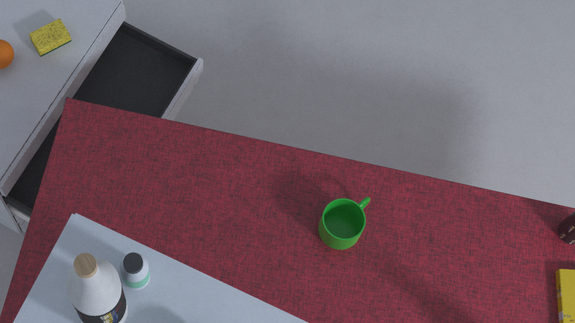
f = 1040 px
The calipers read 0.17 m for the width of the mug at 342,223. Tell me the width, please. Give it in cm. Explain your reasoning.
Actual span = 17.0 cm (your figure)
Answer: 17.0 cm
